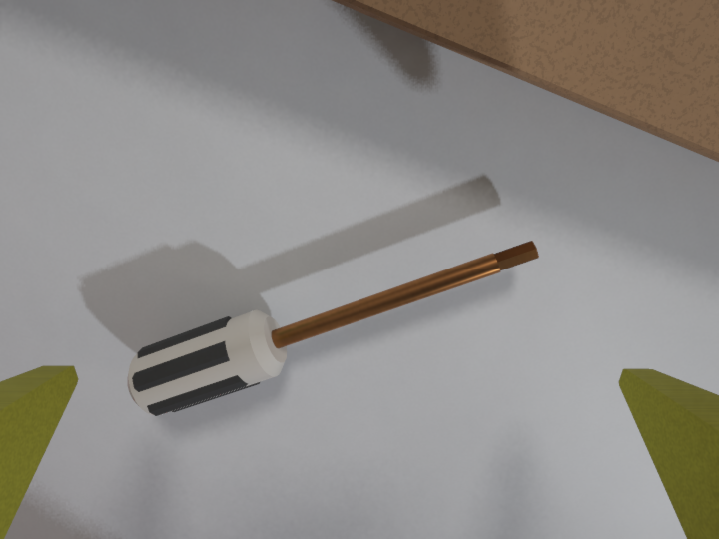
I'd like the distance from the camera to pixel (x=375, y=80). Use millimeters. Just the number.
113

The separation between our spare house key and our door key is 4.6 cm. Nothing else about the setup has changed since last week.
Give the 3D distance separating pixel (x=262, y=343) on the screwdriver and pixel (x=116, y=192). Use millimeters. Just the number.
55

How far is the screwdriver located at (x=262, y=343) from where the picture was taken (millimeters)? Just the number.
126

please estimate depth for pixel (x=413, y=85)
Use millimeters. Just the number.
113

